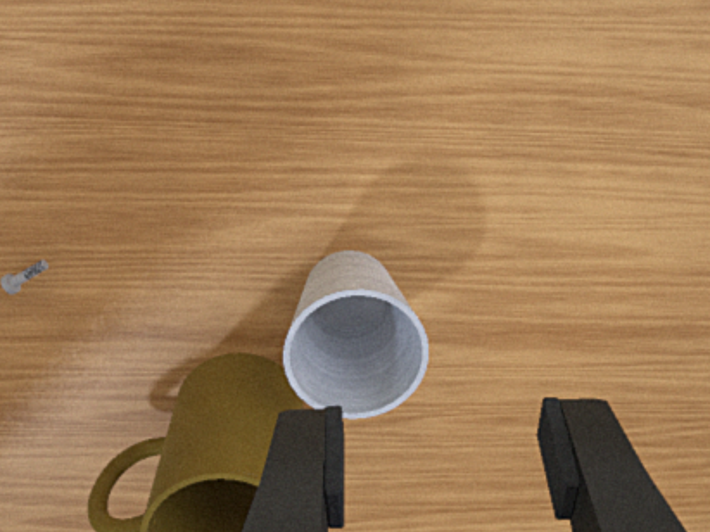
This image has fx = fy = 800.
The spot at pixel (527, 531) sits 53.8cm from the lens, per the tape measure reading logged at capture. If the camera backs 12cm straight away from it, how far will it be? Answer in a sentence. That would be 65.8cm.
